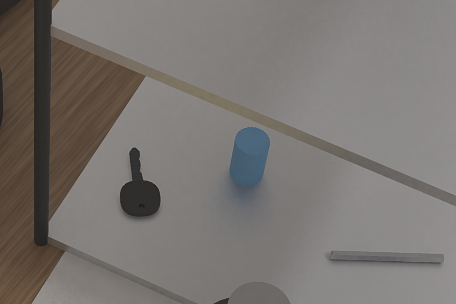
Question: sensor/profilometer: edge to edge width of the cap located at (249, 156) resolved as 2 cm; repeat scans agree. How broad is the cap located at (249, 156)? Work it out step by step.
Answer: Actual size ≈ 2.0 cm (as stated)
Answer: 2.0 cm
